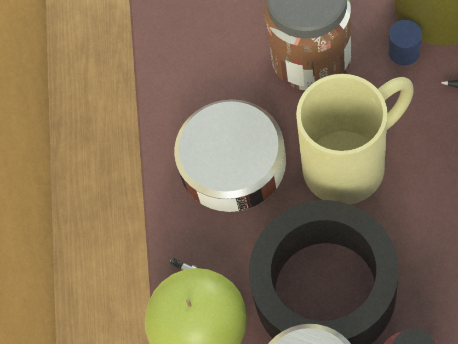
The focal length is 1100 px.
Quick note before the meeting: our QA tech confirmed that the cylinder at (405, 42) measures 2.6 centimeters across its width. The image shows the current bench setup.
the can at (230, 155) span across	8.4 centimeters.
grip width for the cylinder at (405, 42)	2.6 centimeters.
